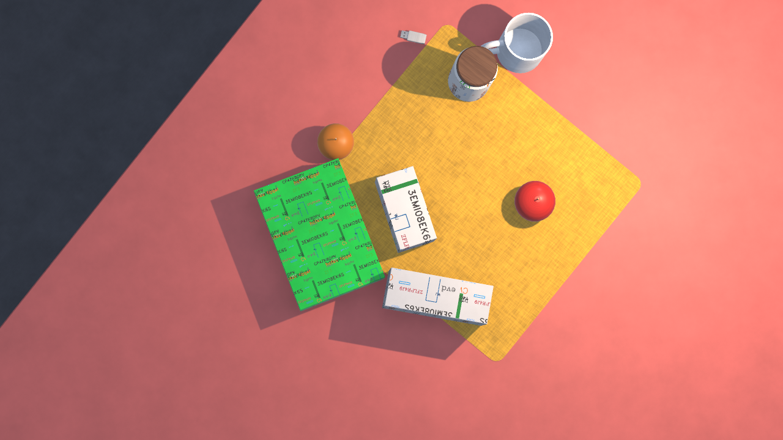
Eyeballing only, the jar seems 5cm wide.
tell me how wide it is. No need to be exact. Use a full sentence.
The width of the jar is 7cm.

